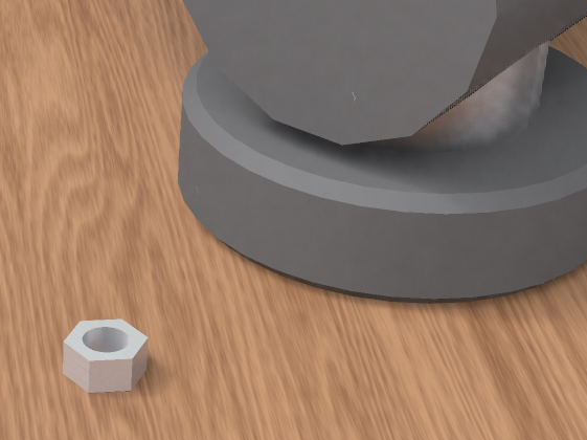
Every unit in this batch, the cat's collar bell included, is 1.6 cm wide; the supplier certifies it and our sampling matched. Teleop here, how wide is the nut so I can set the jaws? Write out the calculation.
Depth ≈ 51.4 cm
Edges: (63, 356), (147, 356)
Span in the image = 147 − 63 = 84 px
Focal length ≈ 1980 px
Real span = depth × span in the image ÷ focal length = 51.4 × 84 ÷ 1980 = 2.2 cm
